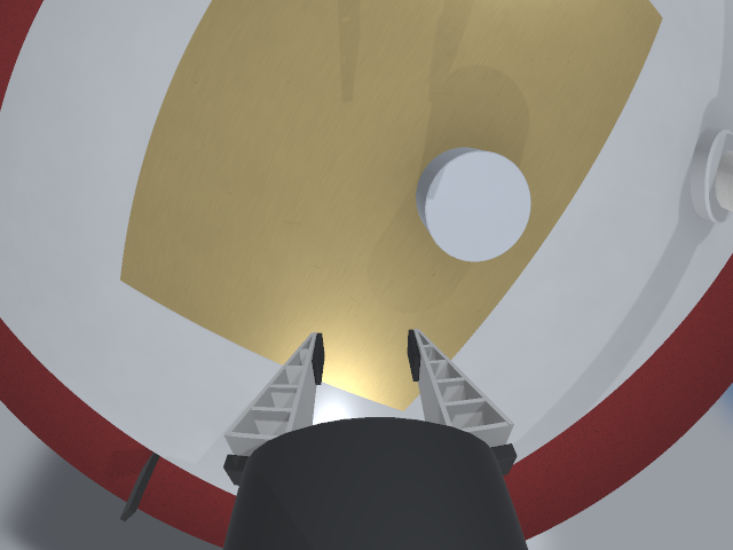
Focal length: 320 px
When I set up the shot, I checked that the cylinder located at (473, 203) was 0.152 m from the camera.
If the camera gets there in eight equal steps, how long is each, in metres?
0.019 m
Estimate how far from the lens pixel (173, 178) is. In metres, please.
0.169 m
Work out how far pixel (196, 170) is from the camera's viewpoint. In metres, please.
0.168 m
